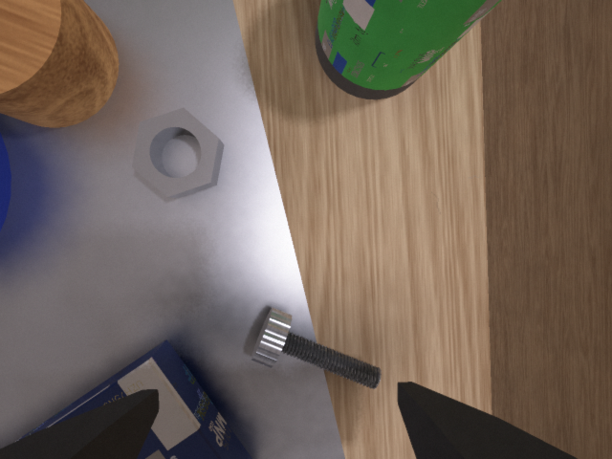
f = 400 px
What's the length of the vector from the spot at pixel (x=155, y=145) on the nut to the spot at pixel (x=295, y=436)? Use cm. 14.7
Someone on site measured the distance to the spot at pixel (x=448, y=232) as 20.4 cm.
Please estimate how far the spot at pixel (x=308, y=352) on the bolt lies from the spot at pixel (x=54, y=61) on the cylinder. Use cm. 15.4
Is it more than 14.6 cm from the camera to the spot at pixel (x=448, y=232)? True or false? true
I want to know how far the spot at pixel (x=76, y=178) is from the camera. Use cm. 18.9
